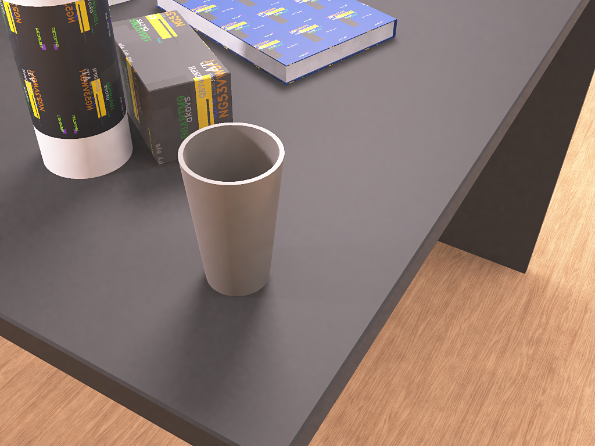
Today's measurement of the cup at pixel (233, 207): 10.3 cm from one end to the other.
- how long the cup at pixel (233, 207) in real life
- It's 10.3 cm long.
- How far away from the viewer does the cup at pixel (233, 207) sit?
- The camera is 37 cm from the cup at pixel (233, 207).
